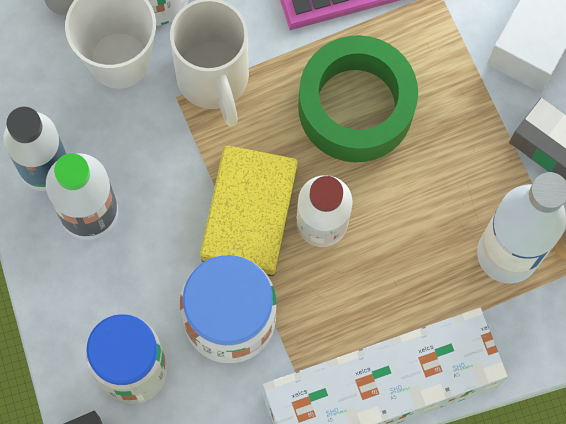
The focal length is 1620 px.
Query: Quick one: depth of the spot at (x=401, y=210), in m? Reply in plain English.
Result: Its depth is about 1.55 metres.
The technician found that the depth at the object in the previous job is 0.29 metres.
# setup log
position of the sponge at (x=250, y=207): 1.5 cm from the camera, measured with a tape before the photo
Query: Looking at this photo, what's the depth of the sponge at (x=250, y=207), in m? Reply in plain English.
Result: It looks closer to 1.52 metres, so I'd double-check that 1.5 cm.
